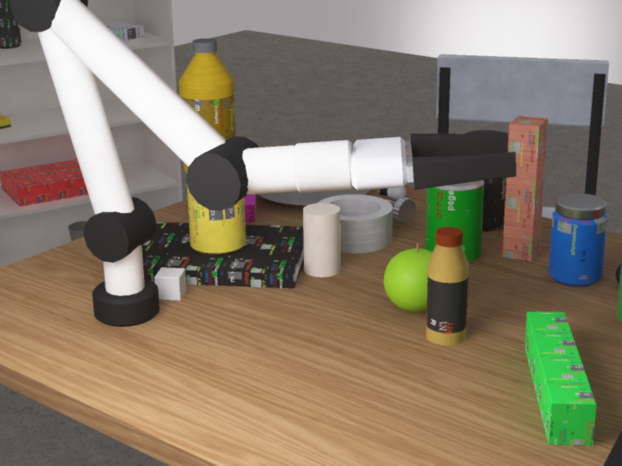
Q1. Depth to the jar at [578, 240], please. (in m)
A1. 1.39 m.

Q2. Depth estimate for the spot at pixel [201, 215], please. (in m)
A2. 1.45 m.

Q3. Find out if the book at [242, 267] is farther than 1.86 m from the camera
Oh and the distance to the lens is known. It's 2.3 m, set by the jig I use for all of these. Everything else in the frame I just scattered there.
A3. Yes.

